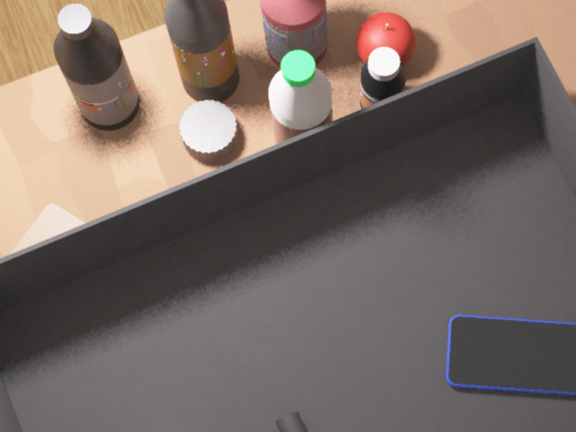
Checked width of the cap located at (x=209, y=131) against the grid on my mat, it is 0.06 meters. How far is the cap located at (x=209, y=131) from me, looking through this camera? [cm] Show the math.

Real span = 6.0 cm (your figure)
Edge pixels: (180, 136), (237, 126)
Apparent span = √((237 - 180)² + (136 - 126)²) = 58 px
Focal length ≈ 1320 px
Depth = focal length · real span / apparent span = 1320 · 6.0 / 58 = 136.6 cm
